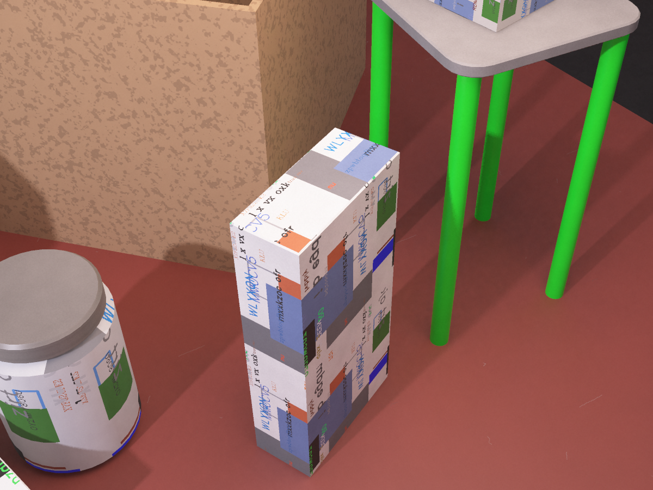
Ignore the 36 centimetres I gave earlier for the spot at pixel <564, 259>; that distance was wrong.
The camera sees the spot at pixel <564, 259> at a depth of 60 centimetres.
